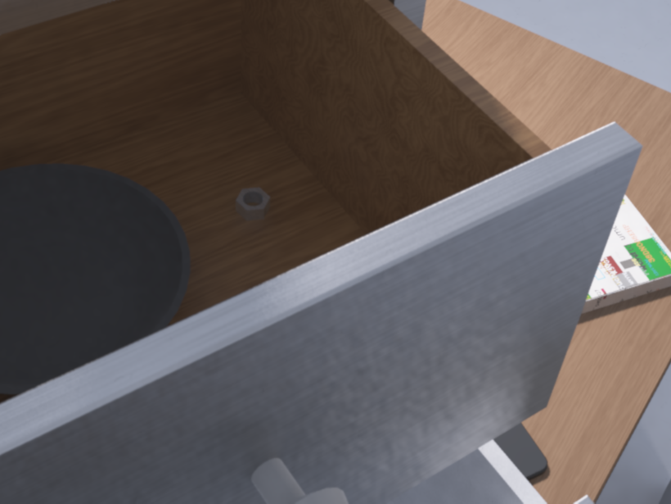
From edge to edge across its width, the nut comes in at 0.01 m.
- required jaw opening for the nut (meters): 0.01
